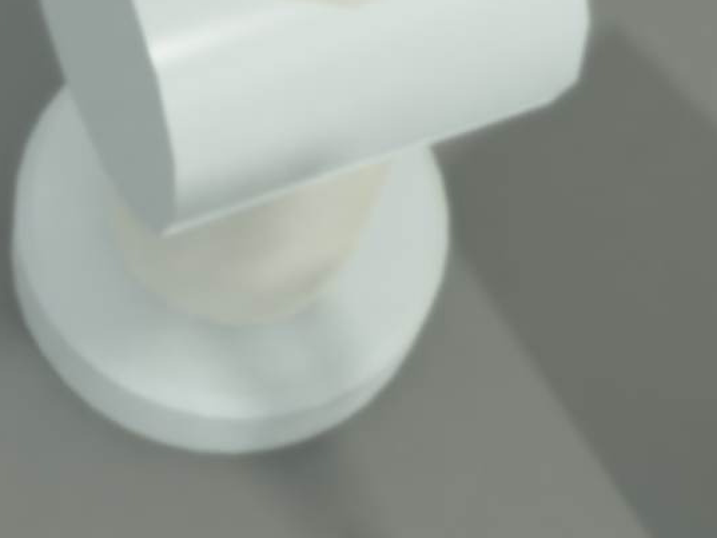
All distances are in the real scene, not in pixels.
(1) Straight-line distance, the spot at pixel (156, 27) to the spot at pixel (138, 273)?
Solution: 15.5 cm
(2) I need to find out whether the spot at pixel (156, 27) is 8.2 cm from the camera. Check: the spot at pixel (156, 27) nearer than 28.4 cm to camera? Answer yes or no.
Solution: No
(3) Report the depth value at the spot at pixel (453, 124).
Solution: 50.8 cm
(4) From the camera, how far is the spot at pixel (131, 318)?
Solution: 60.7 cm
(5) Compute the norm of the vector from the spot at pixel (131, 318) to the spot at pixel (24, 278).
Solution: 3.1 cm
